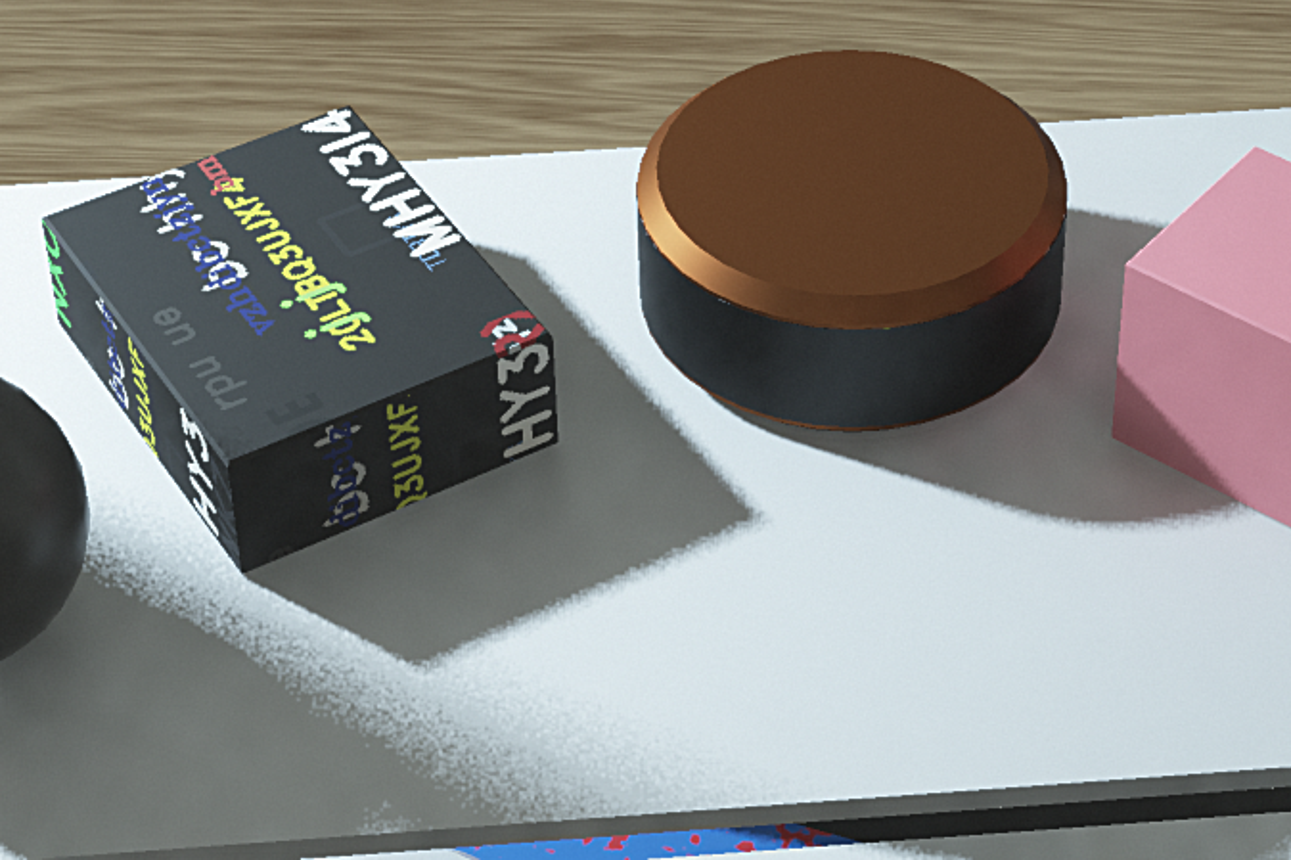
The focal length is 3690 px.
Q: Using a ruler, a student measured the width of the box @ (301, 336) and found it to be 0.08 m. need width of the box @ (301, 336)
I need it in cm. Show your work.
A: Actual size = 8.0 cm (given)
So the width is 8.0 cm.
